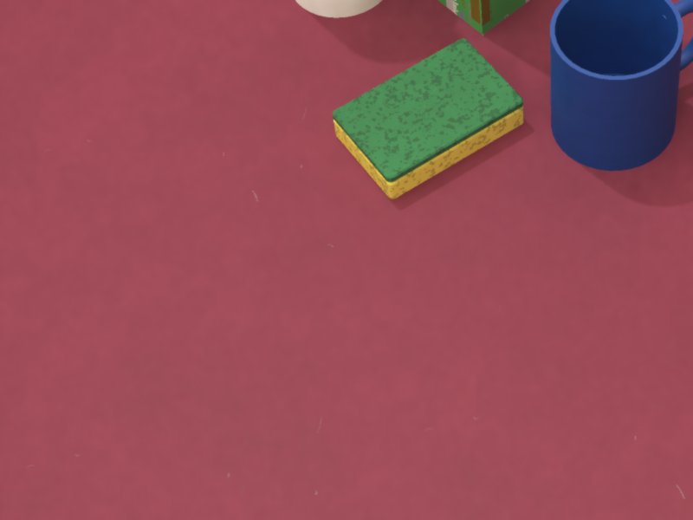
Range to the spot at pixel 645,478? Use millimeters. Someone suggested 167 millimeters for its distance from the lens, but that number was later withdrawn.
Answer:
1055 millimeters
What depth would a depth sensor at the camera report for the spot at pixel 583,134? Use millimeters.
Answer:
1160 millimeters
